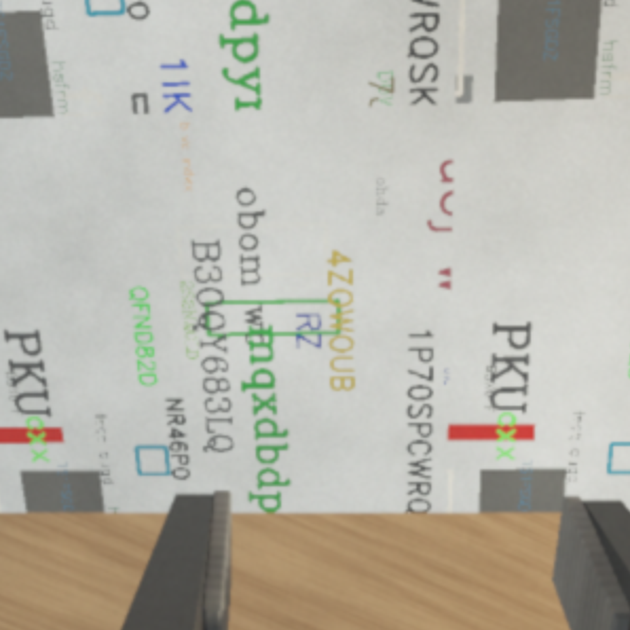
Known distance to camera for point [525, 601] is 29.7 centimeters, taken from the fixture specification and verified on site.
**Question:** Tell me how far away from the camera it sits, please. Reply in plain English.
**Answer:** That's 29.7 centimeters.

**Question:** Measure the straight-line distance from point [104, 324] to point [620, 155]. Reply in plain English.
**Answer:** 13.5 centimeters

